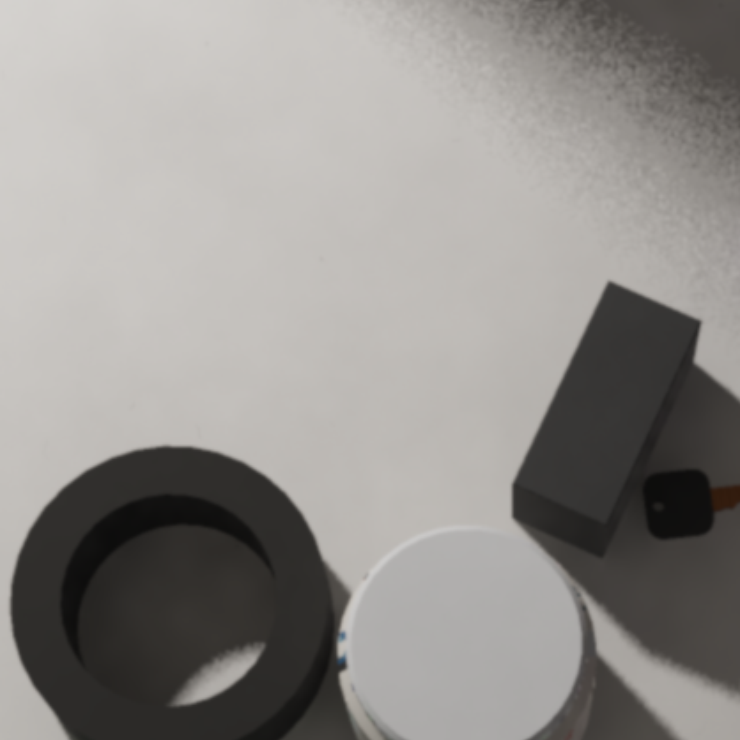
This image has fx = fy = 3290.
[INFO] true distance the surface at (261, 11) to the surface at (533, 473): 22.8 cm.
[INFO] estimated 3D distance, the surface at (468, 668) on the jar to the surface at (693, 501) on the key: 14.6 cm.
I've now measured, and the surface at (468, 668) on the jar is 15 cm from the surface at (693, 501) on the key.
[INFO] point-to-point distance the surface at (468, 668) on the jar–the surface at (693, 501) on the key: 15 cm.
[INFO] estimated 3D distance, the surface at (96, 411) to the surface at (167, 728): 14.4 cm.
